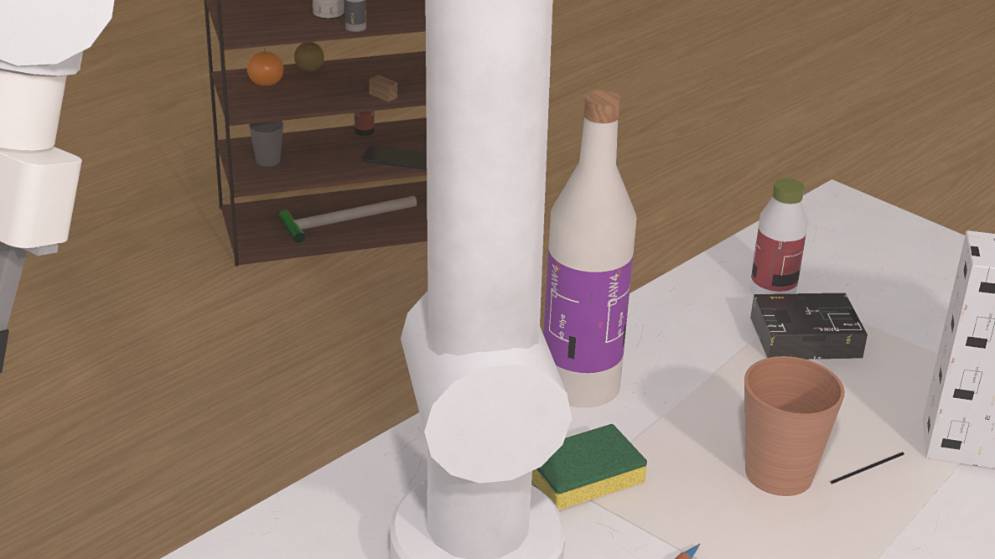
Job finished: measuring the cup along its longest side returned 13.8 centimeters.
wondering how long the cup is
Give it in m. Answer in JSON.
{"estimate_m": 0.138}
